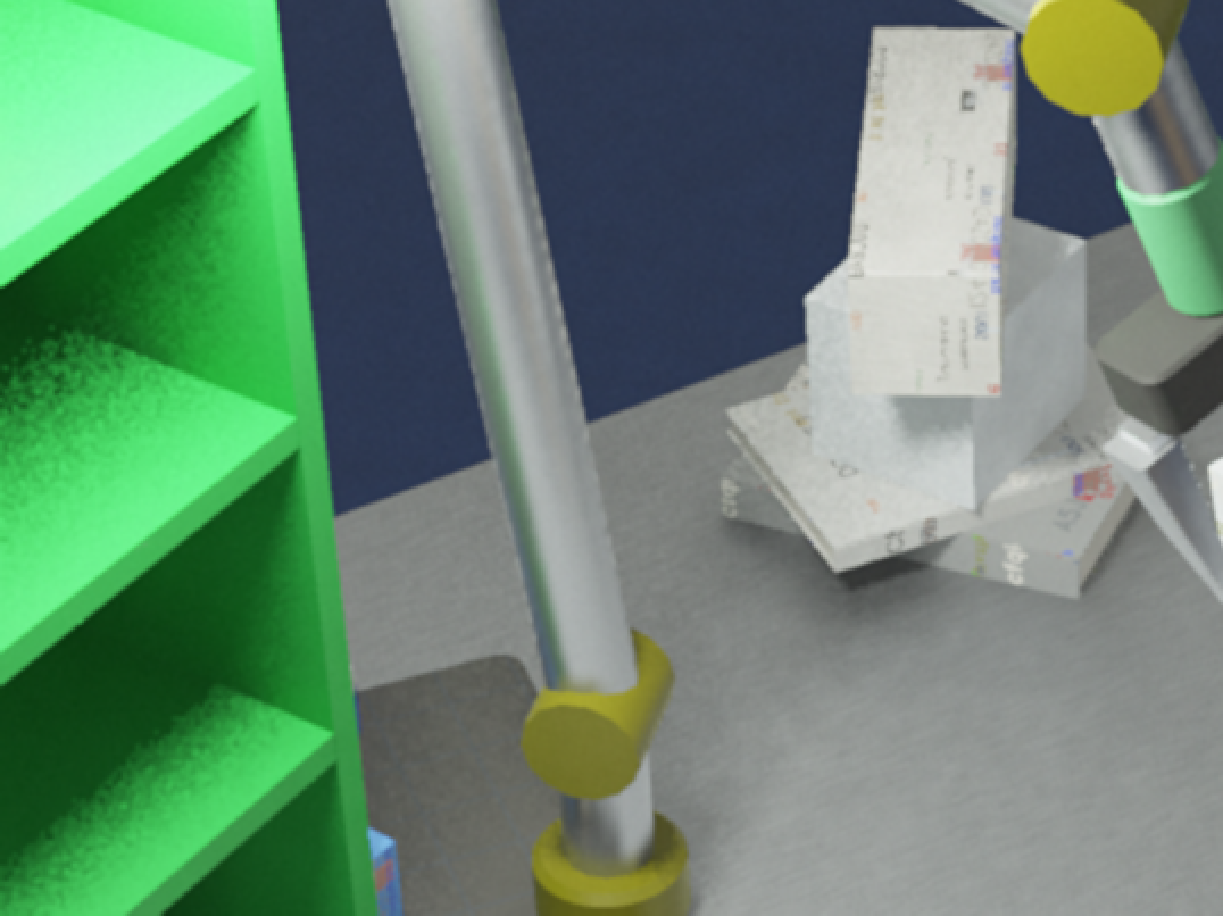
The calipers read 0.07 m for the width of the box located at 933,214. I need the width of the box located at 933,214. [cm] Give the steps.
Real span ≈ 7.0 cm (from the question)
There's nothing to calculate: the width is 7.0 cm.
